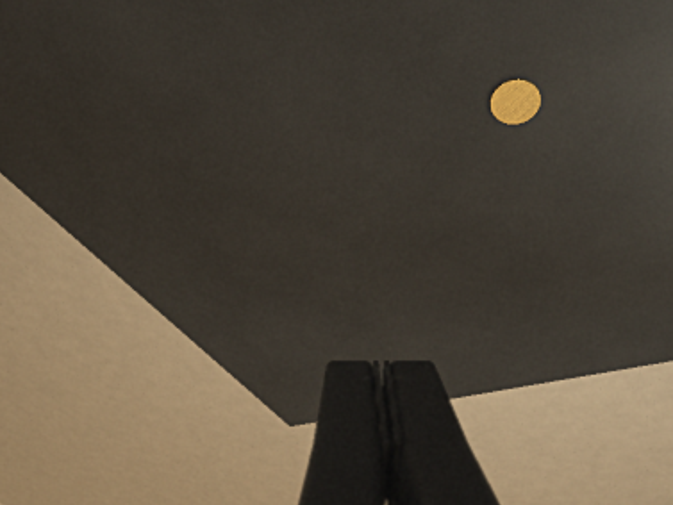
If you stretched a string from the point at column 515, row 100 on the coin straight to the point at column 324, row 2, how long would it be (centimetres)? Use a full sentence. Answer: The Euclidean distance from the point at column 515, row 100 on the coin to the point at column 324, row 2 measures 11 cm.
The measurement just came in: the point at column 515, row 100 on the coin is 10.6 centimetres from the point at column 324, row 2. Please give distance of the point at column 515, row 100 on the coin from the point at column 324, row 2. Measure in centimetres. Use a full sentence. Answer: In the real scene, the point at column 515, row 100 on the coin and the point at column 324, row 2 are separated by 10.6 cm, point to point.
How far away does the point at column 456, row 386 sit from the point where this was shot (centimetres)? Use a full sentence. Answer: The distance between the lens and the point at column 456, row 386 is 45.6 cm.
